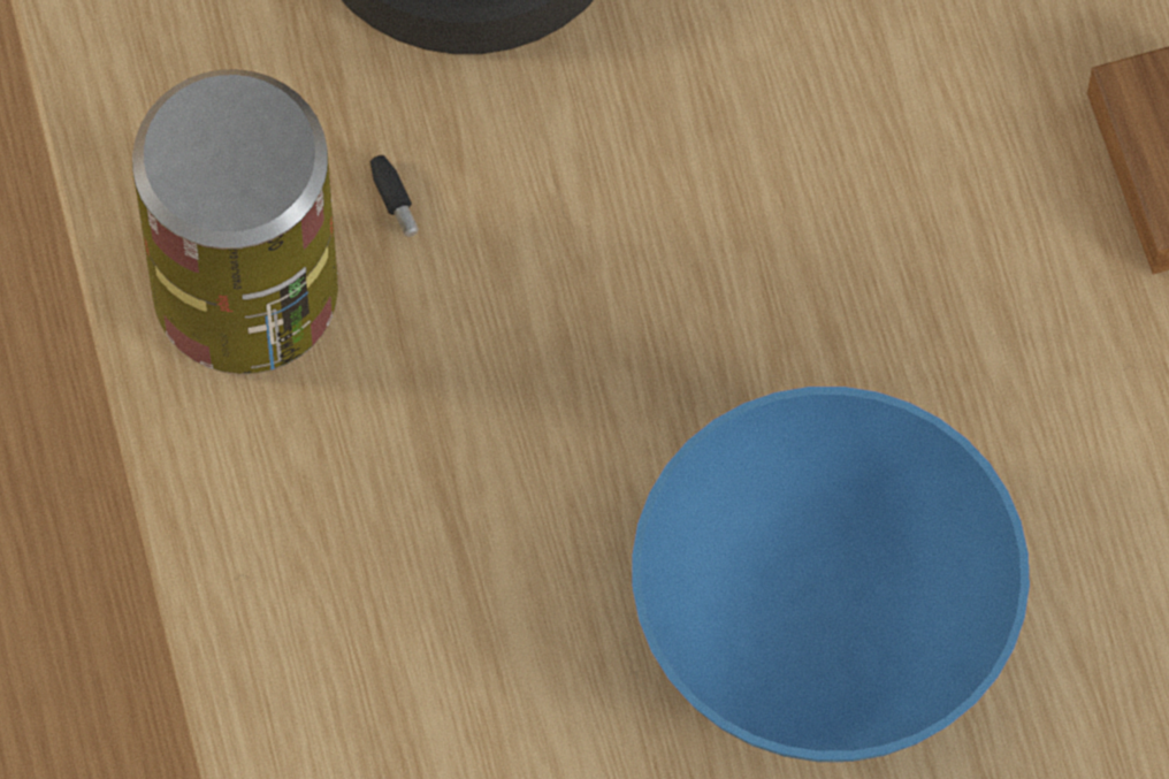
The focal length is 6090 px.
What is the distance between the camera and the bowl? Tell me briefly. Roughly 212 cm.
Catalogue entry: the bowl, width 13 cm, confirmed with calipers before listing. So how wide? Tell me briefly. 13 cm wide.
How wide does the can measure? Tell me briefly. 6 cm wide.
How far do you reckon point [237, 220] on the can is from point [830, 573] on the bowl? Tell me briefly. 24 cm
